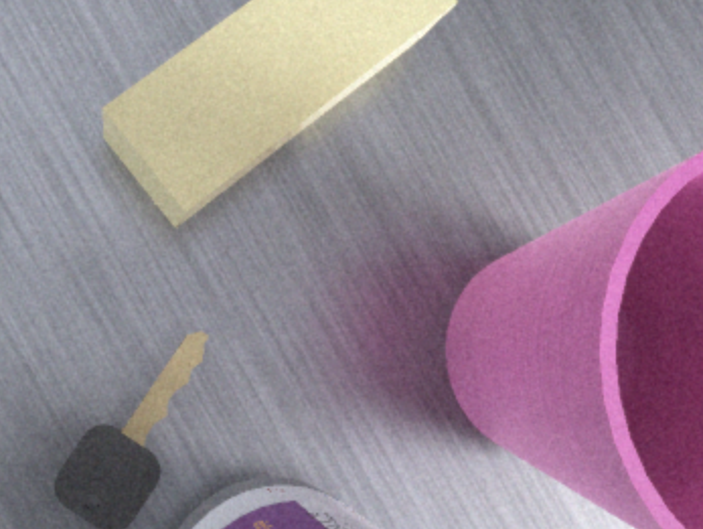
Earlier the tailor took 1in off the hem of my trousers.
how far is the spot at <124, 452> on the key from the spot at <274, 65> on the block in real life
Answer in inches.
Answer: 4.3in
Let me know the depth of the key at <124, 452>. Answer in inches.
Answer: 9.1in
